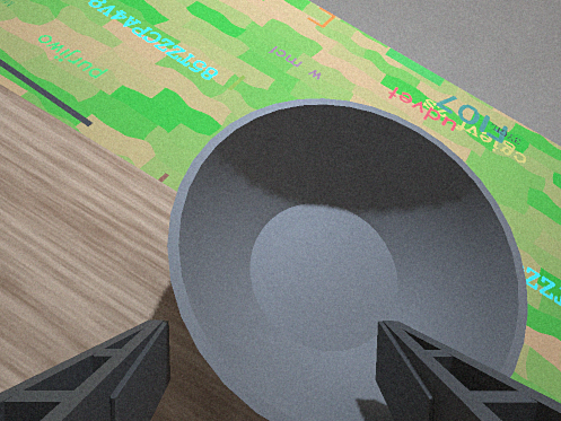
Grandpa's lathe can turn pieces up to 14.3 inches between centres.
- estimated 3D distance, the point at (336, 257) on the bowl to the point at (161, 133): 3.7 inches.
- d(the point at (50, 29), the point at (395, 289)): 8 inches.
